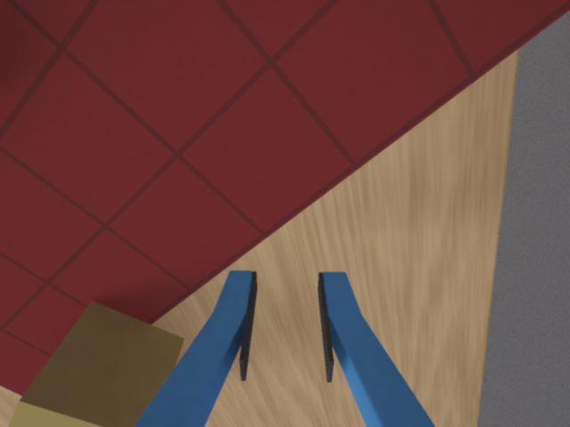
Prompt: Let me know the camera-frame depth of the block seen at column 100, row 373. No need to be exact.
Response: 6 inches

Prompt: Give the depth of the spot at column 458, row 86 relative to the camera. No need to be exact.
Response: 4 inches

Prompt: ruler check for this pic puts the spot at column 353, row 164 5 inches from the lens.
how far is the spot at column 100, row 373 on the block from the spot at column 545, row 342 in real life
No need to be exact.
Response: 65 inches

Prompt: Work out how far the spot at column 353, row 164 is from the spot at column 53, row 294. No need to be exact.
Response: 6 inches

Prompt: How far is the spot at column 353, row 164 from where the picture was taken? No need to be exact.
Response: 5 inches

